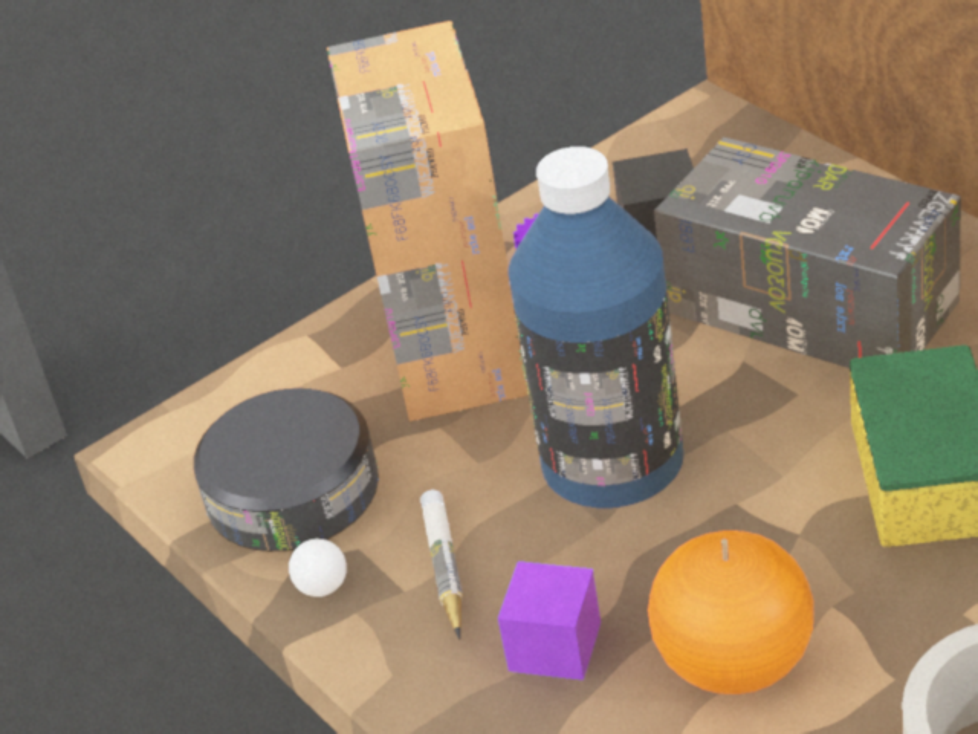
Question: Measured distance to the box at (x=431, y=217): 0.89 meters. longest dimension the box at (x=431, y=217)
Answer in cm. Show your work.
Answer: Distance ≈ 89.0 cm (your figure)
Edges: (394, 34), (473, 405)
Span in the image = sqrt((473 - 394)^2 + (405 - 34)^2) = 379 px
Focal length ≈ 2010 px
Actual span = distance * span in the image / focal length = 89.0 * 379 / 2010 = 16.8 cm
